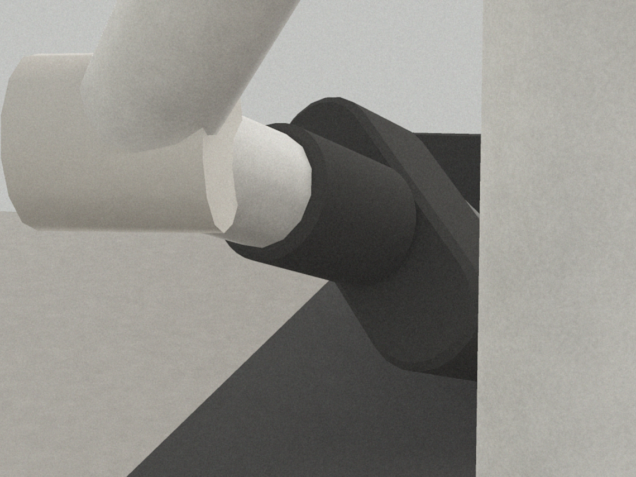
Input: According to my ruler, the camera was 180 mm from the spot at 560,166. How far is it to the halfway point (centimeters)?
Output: 9 centimetres
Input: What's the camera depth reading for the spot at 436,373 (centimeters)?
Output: Approximately 45.4 centimetres
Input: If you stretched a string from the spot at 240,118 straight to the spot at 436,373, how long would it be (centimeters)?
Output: Approximately 14.8 centimetres
